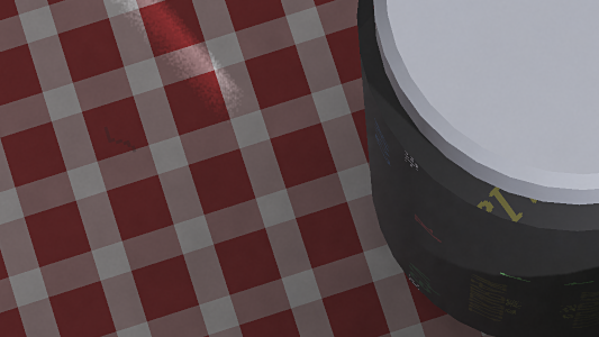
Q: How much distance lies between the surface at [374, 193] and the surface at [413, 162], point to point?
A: 9.3 cm.
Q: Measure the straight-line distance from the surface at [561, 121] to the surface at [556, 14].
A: 1.7 cm.
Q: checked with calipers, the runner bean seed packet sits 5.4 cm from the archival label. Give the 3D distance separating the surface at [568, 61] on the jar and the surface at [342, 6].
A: 15.3 cm.
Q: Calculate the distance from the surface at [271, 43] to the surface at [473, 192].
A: 14 cm.
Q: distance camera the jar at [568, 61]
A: 45.6 cm.
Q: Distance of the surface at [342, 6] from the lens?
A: 60.4 cm.
